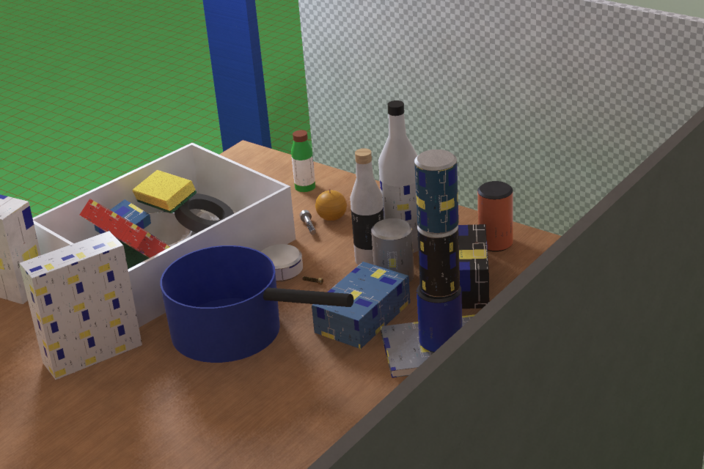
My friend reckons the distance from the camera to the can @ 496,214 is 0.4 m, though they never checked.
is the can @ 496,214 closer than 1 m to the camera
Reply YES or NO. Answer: NO
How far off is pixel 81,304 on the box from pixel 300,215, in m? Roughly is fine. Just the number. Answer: 0.6
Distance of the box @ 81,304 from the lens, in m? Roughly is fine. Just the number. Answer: 2.2
